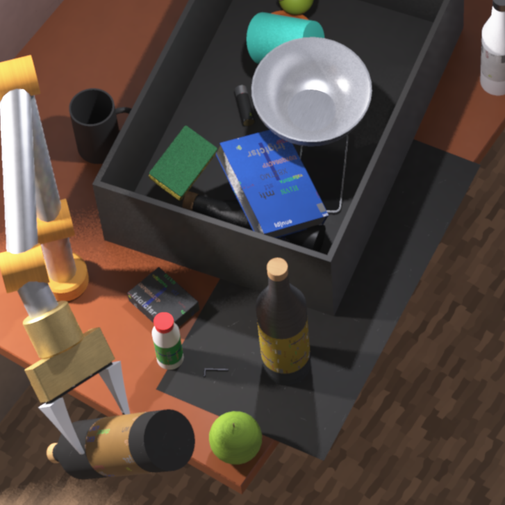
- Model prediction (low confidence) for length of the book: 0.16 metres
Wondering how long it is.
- Looks like 0.18 metres.
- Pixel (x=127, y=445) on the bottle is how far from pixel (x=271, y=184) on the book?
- ~0.57 metres
